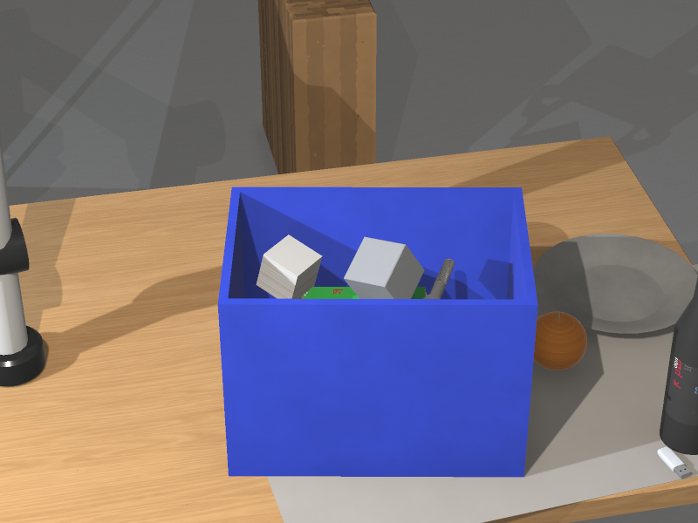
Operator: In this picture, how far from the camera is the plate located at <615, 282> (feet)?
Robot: About 6.4 ft
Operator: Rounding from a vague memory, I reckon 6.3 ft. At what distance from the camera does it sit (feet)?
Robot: About 6.4 ft
